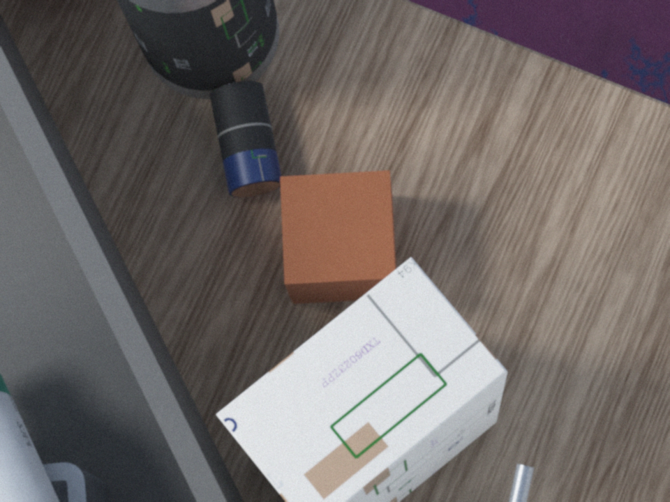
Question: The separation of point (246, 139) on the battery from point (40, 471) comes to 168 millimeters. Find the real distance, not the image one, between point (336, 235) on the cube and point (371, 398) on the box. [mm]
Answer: As the crow flies, point (336, 235) on the cube to point (371, 398) on the box is 127 millimeters.

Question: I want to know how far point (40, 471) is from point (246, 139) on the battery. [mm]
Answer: Measured point to point, point (246, 139) on the battery and point (40, 471) are 168 millimeters apart.

